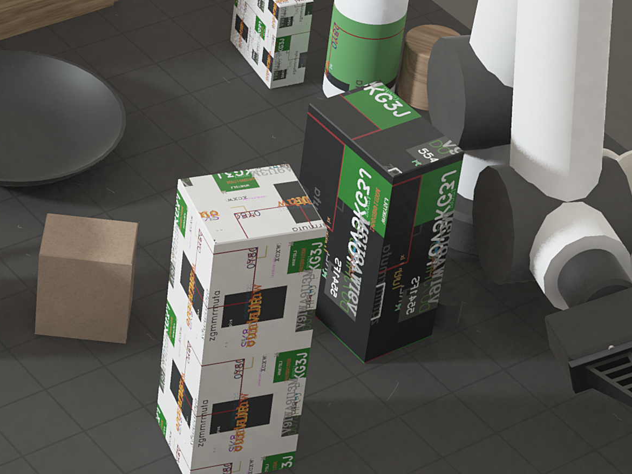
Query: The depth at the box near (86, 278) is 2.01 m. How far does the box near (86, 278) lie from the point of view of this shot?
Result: 2.01 m
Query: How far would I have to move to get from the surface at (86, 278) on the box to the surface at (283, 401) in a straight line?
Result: 0.21 m
